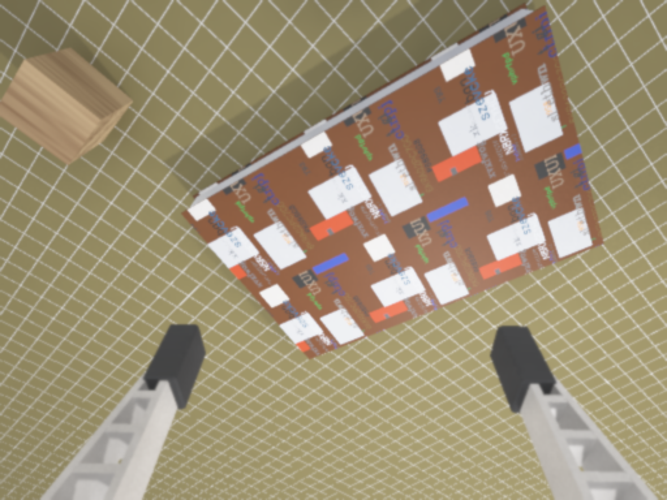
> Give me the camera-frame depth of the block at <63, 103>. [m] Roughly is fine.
It's roughly 0.17 meters from the lens.
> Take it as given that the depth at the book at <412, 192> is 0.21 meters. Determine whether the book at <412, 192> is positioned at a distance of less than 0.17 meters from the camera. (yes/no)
No
